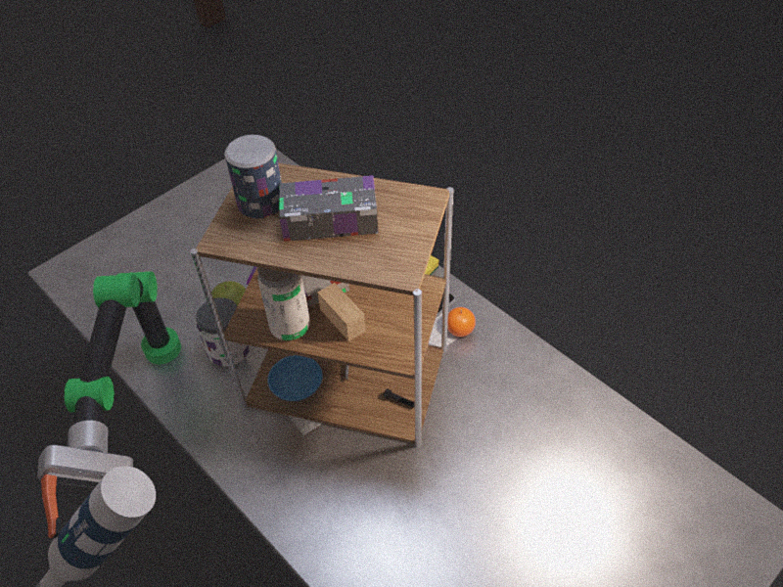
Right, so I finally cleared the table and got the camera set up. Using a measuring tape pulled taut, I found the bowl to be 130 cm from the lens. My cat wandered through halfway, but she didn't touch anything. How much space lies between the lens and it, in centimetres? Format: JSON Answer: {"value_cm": 130}
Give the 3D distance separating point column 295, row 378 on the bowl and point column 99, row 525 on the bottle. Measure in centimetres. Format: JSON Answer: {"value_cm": 46.6}
